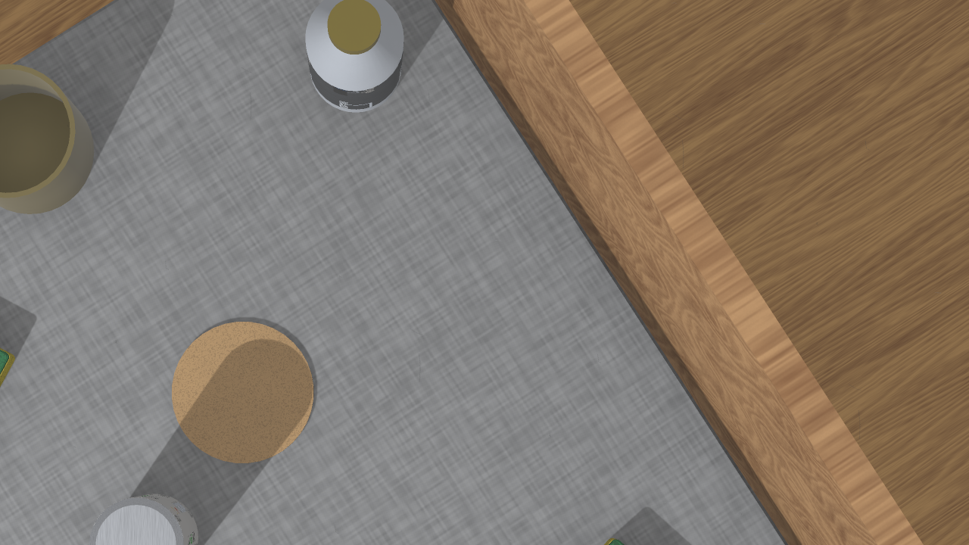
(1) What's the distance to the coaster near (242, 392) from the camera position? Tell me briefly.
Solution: Seen from the camera, the coaster near (242, 392) lies at a depth of 1.62 m.
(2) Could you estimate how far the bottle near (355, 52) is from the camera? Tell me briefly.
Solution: In camera coordinates, the bottle near (355, 52) has a depth of 1.48 m.
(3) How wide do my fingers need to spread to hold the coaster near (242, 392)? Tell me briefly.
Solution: In reality, the coaster near (242, 392) is 0.09 m wide.
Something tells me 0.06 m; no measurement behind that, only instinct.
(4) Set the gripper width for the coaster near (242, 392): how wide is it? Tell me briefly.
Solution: The coaster near (242, 392) measures 0.09 m across.
